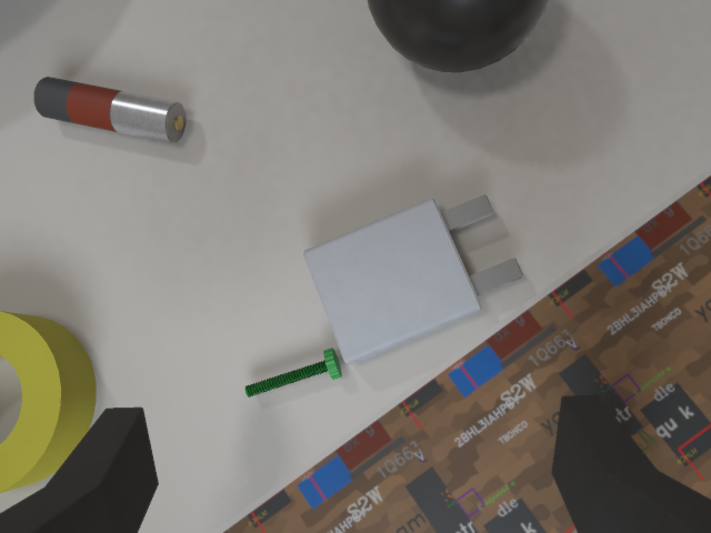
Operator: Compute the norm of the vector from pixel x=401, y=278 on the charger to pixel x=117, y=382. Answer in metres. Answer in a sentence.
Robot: The direct distance between pixel x=401, y=278 on the charger and pixel x=117, y=382 works out to 0.102 m.
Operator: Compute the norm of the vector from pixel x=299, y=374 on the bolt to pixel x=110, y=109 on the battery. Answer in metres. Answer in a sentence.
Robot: In the real scene, pixel x=299, y=374 on the bolt and pixel x=110, y=109 on the battery are separated by 0.109 m, point to point.
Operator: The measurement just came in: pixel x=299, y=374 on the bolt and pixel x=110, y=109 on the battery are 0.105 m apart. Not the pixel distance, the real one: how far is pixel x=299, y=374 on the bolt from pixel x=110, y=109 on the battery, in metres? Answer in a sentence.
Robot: The segment joining pixel x=299, y=374 on the bolt and pixel x=110, y=109 on the battery has a length of 0.105 m.
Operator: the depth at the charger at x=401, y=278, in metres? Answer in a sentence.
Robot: Seen from the camera, the charger at x=401, y=278 lies at a depth of 0.169 m.
